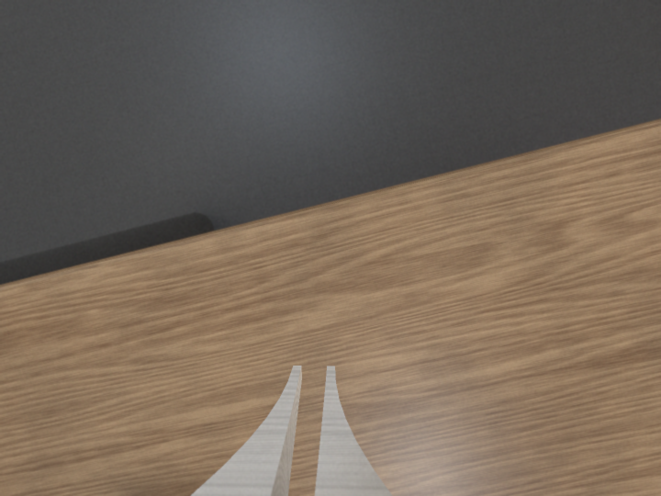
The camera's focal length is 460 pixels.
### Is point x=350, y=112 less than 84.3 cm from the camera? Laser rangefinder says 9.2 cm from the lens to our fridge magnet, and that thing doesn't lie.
no

